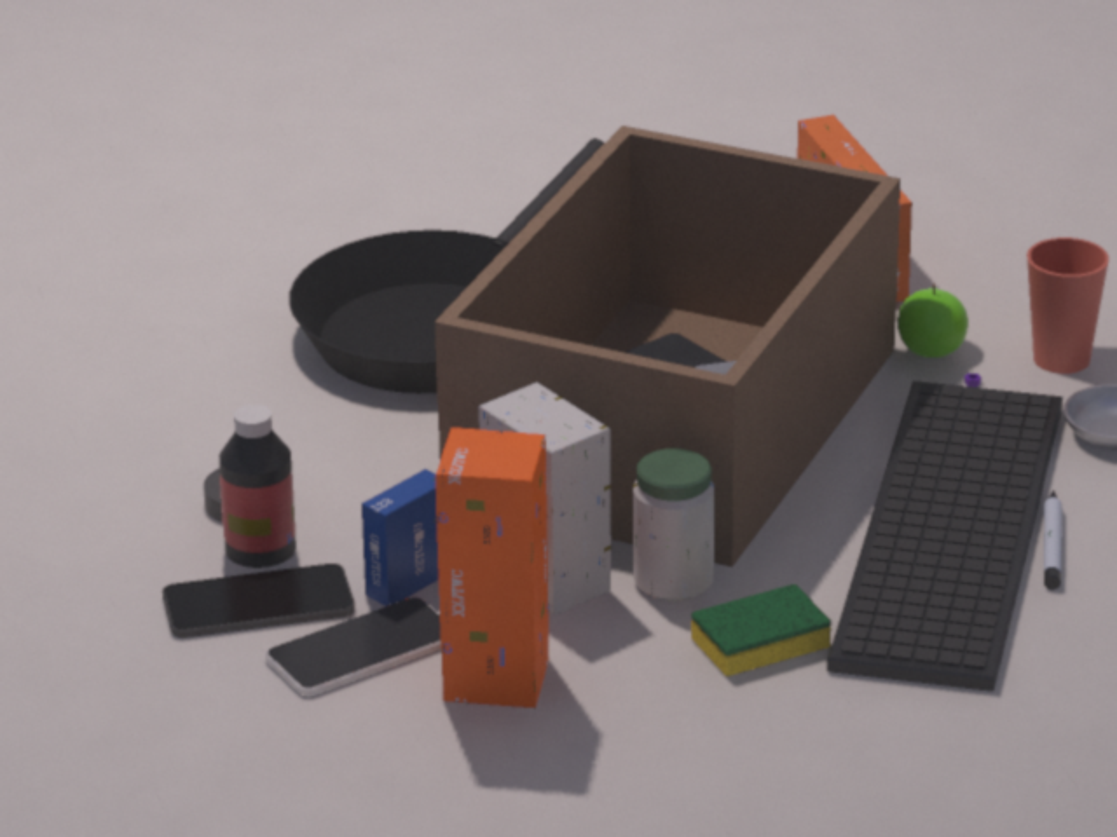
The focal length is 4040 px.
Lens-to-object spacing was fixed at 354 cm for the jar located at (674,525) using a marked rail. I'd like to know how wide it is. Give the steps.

Depth = 354.0 cm (from the question)
Endpoints: (634, 524), (712, 524)
Apparent size = 712 − 634 = 78 px
Real size = depth × apparent size ÷ focal length = 354.0 × 78 ÷ 4040 = 6.8 cm
